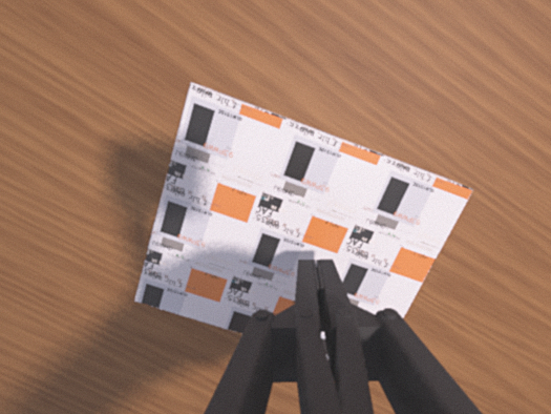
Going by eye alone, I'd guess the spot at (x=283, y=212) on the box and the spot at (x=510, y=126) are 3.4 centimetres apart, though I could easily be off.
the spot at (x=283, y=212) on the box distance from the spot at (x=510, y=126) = 14.4 centimetres.
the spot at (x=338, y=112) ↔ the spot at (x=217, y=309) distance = 13.9 centimetres.
